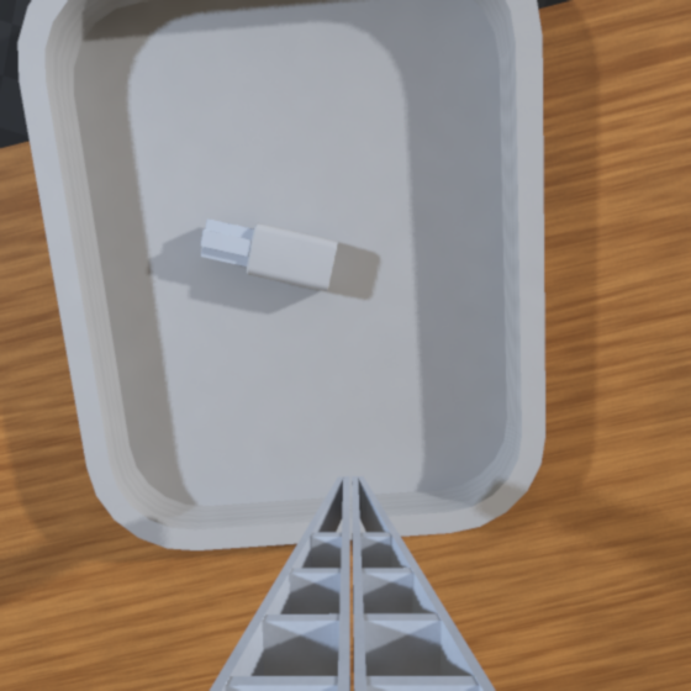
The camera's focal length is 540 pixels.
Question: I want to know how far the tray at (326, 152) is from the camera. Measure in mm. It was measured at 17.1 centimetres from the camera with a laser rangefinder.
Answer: 171 mm

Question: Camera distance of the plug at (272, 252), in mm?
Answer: 165 mm

